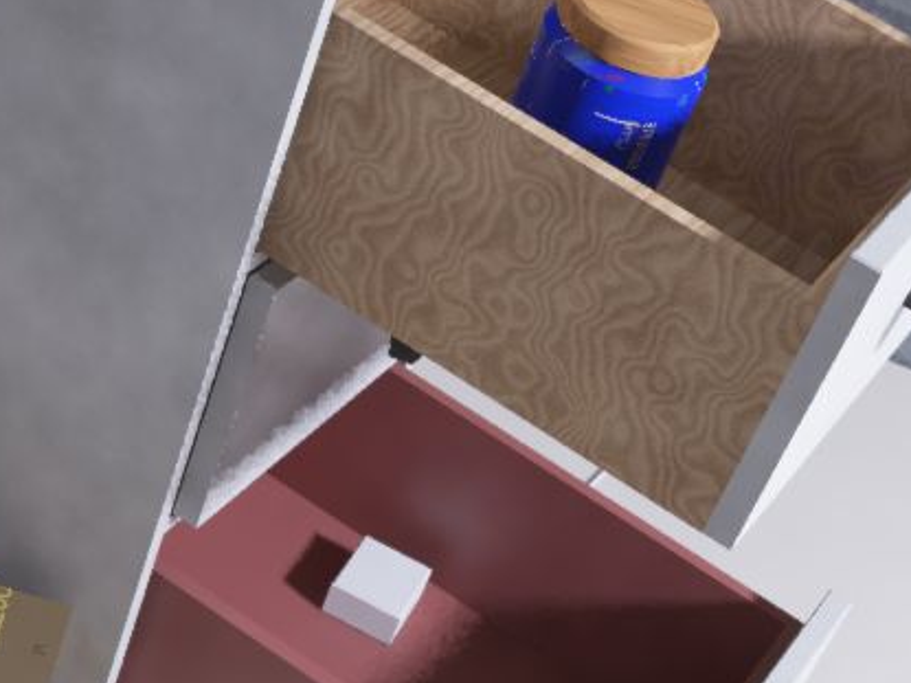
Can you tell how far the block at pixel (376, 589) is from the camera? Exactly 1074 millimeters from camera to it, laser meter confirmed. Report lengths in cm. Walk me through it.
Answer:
Distance from the camera = 107.4 cm (from the question)
Answer: 107.4 cm
